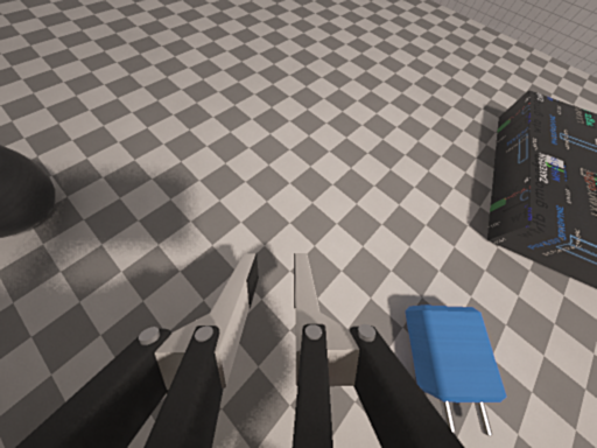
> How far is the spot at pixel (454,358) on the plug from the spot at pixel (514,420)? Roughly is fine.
6 cm
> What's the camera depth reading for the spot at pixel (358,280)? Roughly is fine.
It's 14 cm away.
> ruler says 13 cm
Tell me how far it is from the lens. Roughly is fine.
13 cm.
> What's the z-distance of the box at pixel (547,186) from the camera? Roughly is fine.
Depth: 14 cm.
